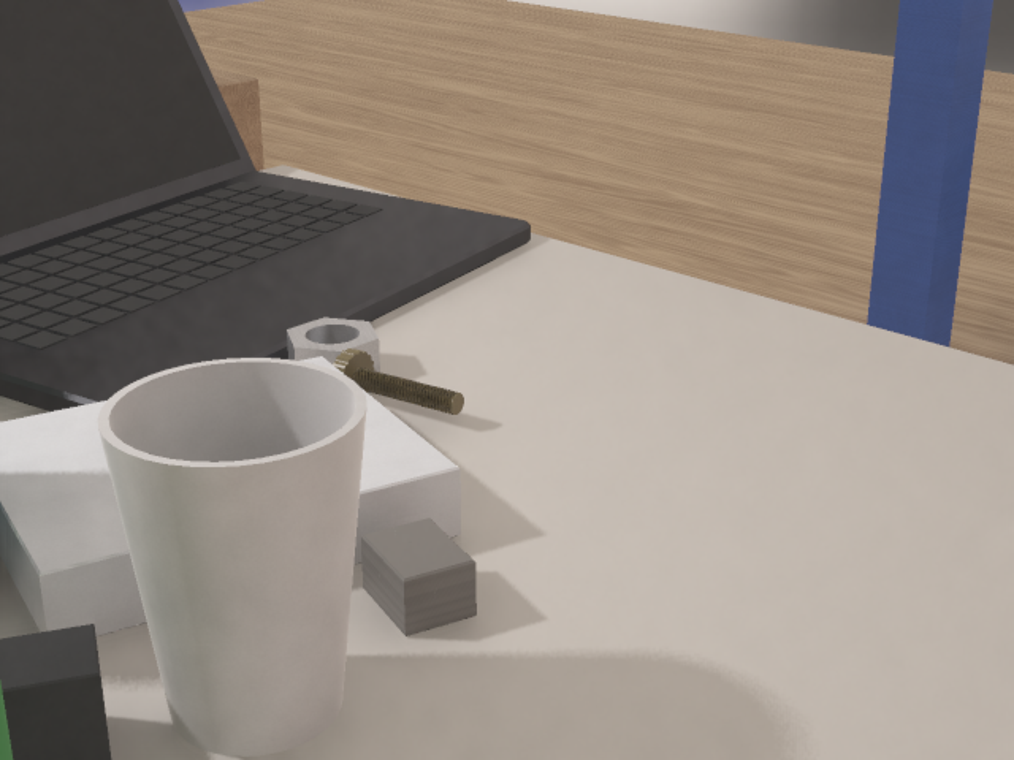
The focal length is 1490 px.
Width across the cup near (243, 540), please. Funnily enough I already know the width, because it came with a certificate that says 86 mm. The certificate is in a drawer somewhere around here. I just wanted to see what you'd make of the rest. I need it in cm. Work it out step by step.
Real span = 8.6 cm (given)
No estimate is needed, so the answer is 8.6 cm.
